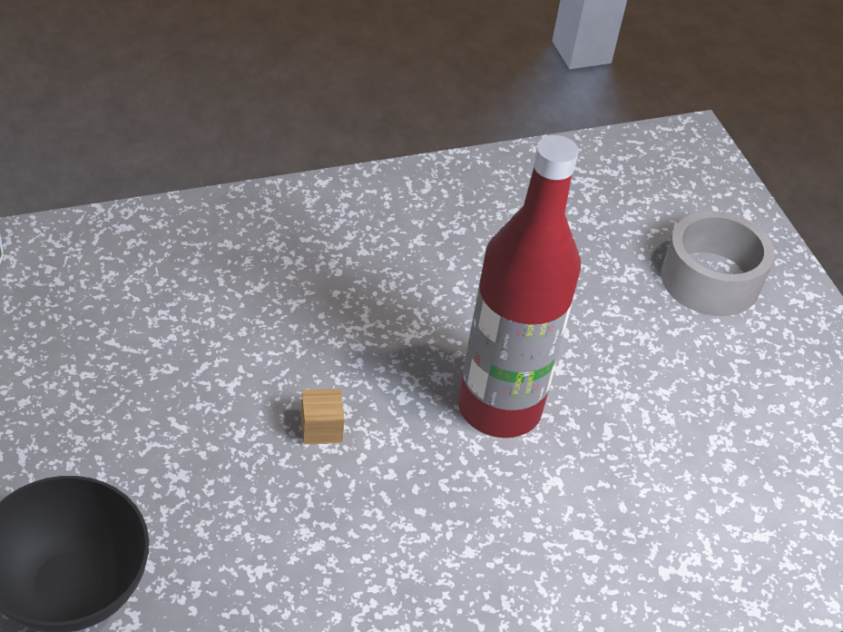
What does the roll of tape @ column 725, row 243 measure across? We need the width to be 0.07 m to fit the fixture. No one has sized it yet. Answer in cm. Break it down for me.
Depth ≈ 127.1 cm
Edges: (668, 247), (765, 279)
Size in the image = √((765 − 668)² + (279 − 247)²) = 102 px
Focal length ≈ 1360 px
True size = depth × size in the image ÷ focal length = 127.1 × 102 ÷ 1360 = 9.5 cm
